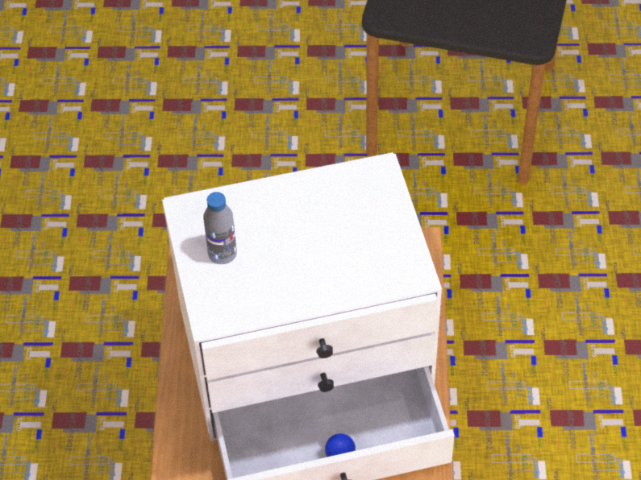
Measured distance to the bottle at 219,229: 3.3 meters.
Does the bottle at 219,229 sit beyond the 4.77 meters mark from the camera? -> Nope
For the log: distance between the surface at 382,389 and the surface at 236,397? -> 0.4 meters
